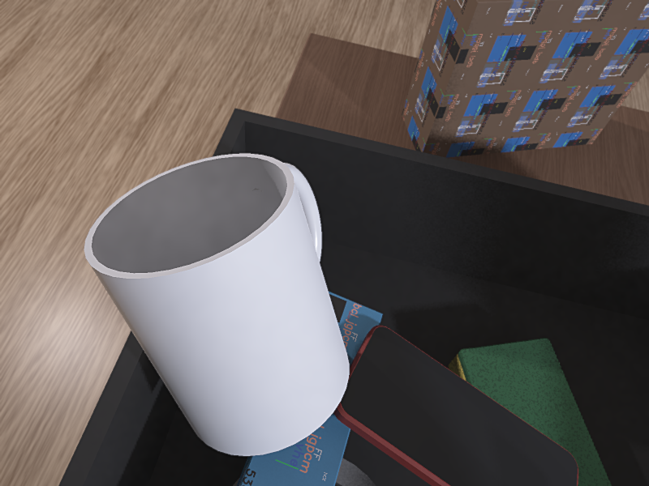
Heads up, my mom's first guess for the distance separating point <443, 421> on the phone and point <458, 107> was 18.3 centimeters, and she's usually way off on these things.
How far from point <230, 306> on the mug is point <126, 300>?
Approx. 3.9 centimeters
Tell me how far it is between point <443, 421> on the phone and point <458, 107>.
Approx. 28.1 centimeters
